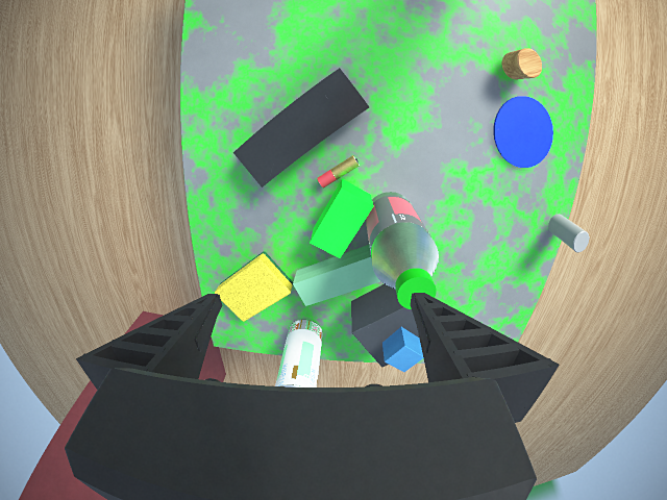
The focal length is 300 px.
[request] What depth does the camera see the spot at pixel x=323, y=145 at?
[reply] The camera is 334 mm from the spot at pixel x=323, y=145.
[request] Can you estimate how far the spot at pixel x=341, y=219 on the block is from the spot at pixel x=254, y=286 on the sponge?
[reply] I'd say 158 mm.
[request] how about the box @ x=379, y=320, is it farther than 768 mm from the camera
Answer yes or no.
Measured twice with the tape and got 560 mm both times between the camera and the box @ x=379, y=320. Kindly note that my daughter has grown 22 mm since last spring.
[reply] No
